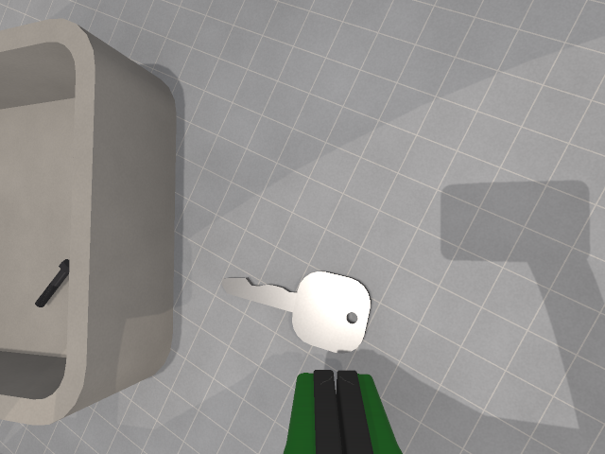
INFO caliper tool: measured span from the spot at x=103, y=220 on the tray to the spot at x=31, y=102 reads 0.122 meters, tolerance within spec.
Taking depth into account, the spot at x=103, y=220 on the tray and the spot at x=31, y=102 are 0.122 meters apart.
